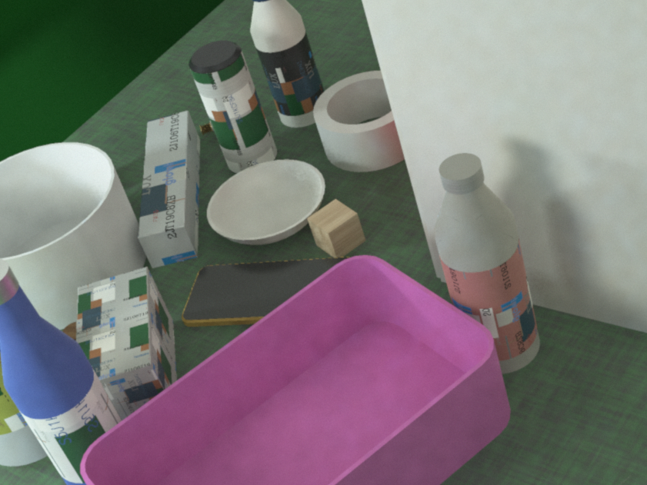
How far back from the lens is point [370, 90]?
About 1.206m
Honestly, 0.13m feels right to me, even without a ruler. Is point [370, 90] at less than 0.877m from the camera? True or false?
False
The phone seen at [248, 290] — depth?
About 1.064m
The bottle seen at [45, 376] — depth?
About 0.831m
